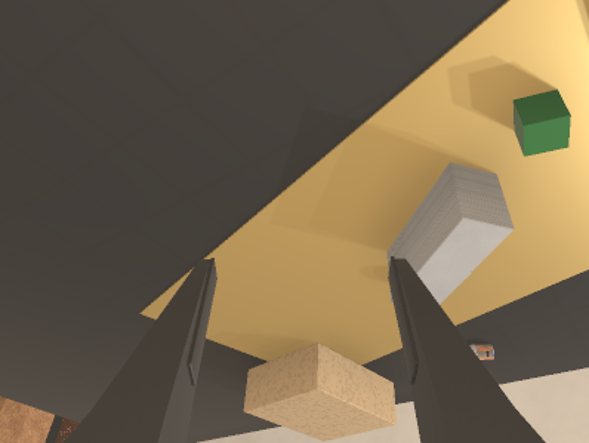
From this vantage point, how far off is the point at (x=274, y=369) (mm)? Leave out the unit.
501
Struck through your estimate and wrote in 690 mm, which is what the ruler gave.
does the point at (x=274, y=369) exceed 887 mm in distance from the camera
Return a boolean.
false
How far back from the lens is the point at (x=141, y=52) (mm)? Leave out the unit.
335
